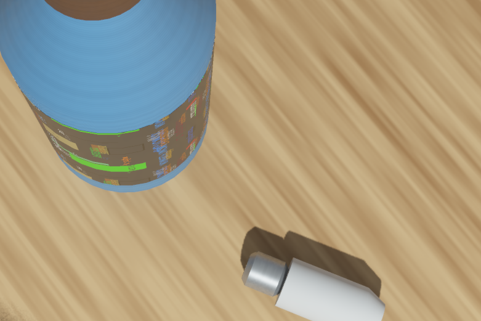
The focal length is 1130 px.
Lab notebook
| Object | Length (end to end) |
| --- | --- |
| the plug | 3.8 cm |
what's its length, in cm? 3.8
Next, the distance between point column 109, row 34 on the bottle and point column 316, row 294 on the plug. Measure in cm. 11.7
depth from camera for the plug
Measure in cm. 29.6
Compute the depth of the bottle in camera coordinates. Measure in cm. 21.1
